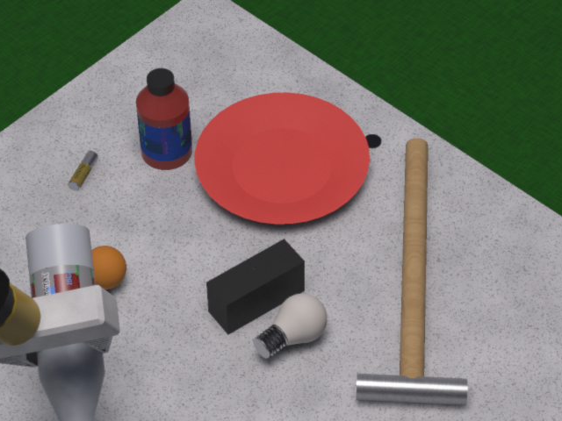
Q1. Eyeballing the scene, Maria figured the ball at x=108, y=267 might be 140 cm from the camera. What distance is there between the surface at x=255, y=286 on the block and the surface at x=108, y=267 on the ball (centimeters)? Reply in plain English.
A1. The distance is about 16 cm.

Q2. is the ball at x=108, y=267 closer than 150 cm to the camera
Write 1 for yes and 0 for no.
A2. 0

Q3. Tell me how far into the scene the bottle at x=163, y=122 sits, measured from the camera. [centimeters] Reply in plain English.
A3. Depth: 196 cm.

